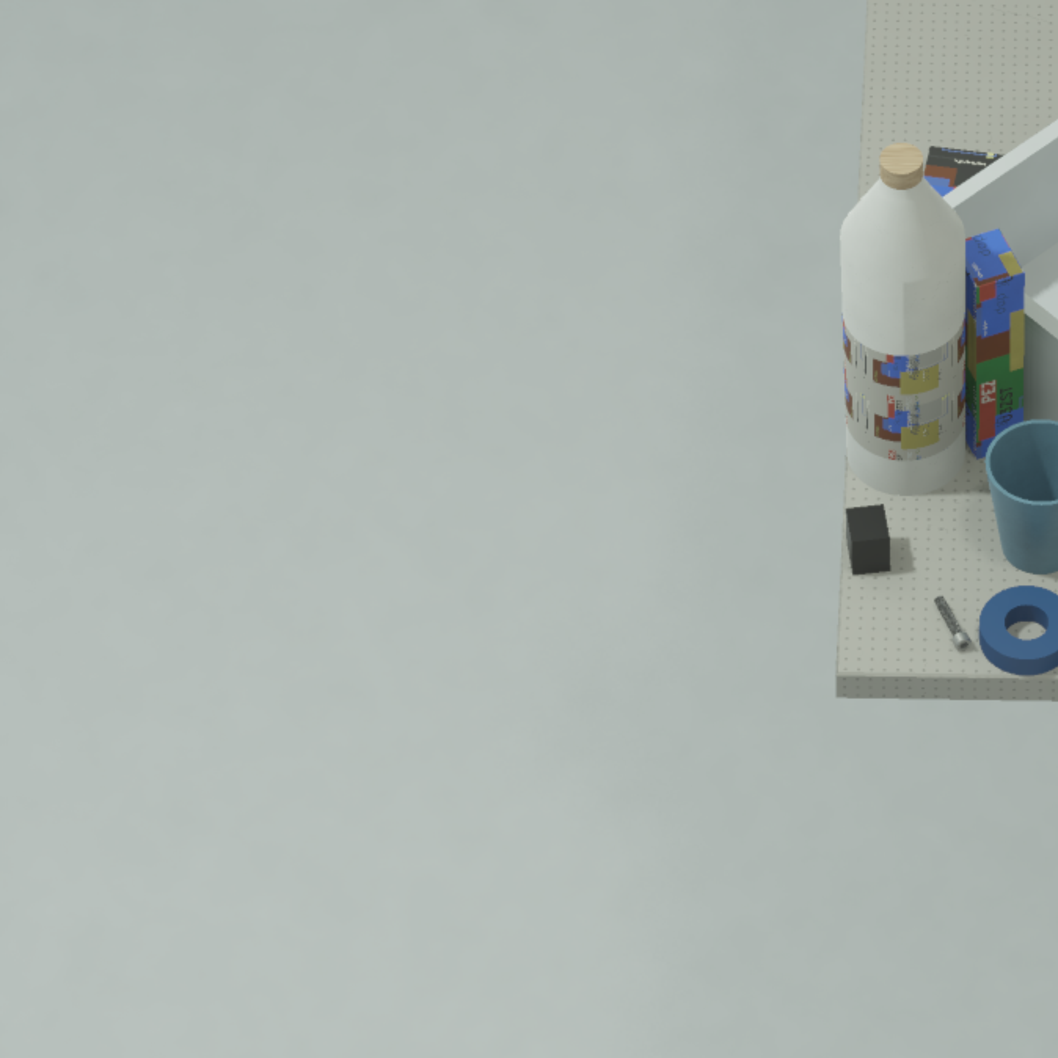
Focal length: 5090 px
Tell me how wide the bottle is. 0.09m
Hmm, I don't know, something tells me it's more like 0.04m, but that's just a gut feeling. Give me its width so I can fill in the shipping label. 0.09m
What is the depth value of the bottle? 3.59m
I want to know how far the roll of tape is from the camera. 3.62m
